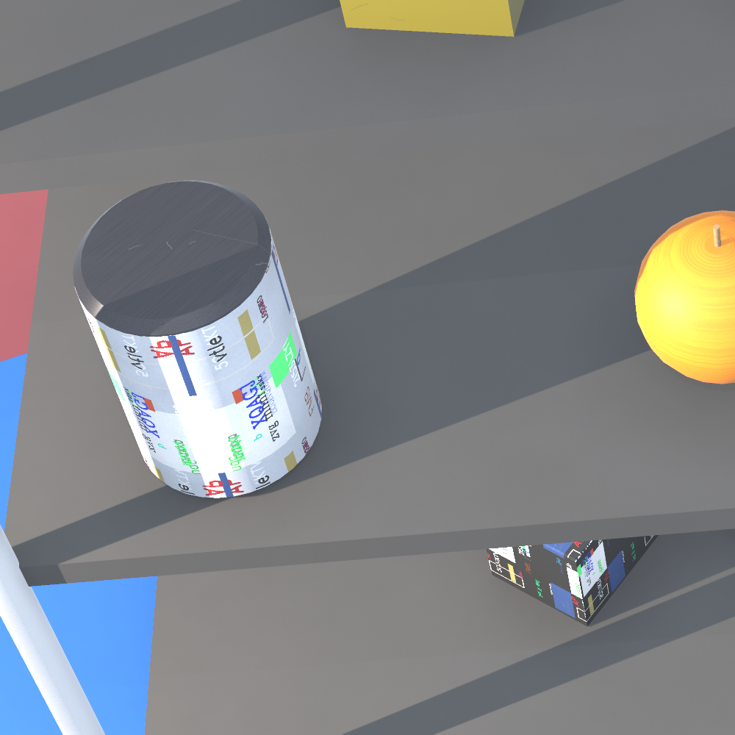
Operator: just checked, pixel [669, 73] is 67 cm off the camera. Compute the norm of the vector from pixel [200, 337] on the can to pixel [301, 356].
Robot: I get 6.1 cm.
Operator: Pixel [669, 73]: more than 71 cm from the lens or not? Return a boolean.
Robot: false
